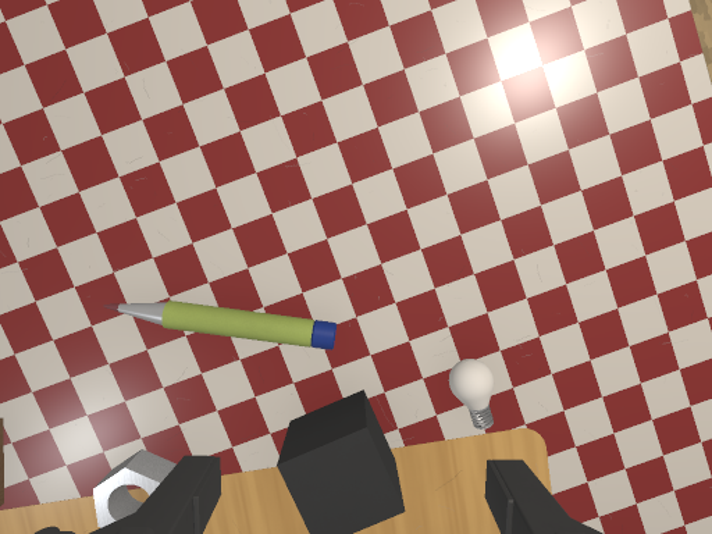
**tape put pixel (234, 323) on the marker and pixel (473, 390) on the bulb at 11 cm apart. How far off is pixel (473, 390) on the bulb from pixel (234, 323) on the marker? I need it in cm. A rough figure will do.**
It comes to 11 cm.

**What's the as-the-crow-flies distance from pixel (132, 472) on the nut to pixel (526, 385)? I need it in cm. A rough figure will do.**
I get 19 cm.

